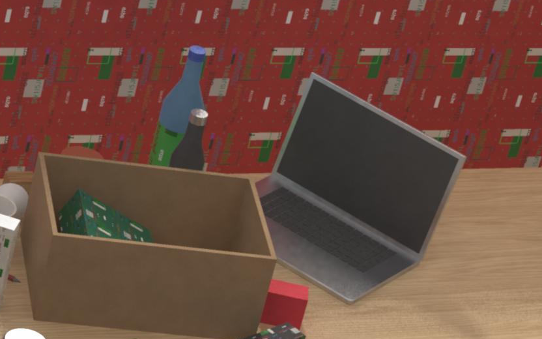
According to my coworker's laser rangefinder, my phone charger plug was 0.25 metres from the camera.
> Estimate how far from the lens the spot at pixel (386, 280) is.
about 5 metres
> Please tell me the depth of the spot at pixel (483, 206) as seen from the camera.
about 5.33 metres
